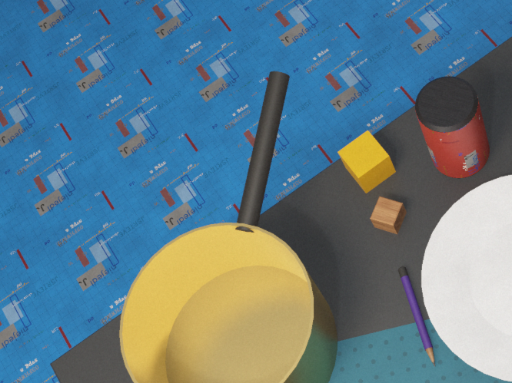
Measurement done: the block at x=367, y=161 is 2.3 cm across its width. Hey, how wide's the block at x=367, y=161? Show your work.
Physical span ≈ 2.3 cm (given)
No estimate is needed, so the answer is 2.3 cm.
